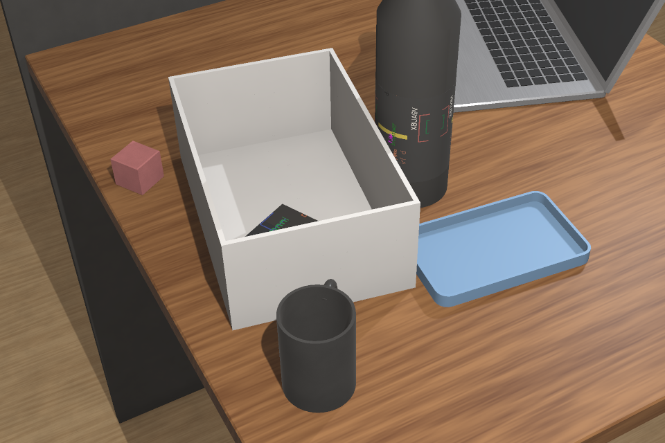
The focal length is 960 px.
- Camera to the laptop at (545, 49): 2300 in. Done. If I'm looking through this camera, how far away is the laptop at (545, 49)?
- That 2300 in doesn't fit this picture. I'd estimate 52.9 in.
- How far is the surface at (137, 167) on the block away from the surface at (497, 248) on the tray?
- about 16.7 in
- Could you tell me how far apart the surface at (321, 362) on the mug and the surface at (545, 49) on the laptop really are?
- about 26.9 in
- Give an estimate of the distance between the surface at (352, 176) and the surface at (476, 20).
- about 15.4 in
